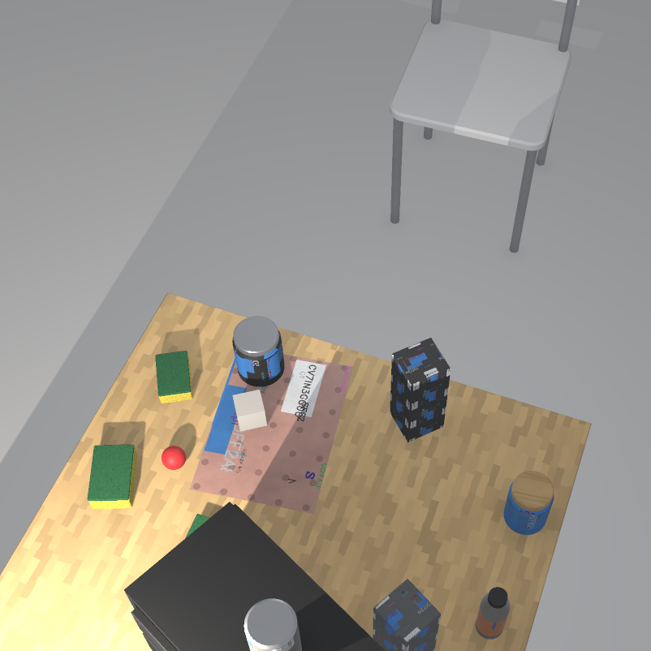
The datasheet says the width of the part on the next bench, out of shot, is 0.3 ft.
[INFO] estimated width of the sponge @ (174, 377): 0.2 ft
